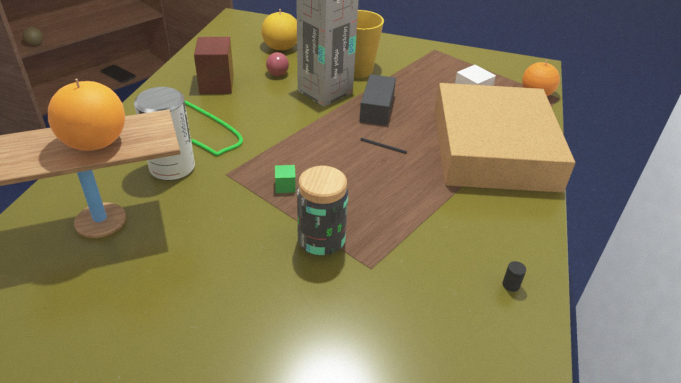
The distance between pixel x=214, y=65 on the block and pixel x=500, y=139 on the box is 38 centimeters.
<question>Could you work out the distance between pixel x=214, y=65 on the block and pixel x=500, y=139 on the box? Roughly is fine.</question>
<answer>38 centimeters</answer>
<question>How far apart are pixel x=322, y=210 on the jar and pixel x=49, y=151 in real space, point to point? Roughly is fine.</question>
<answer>25 centimeters</answer>
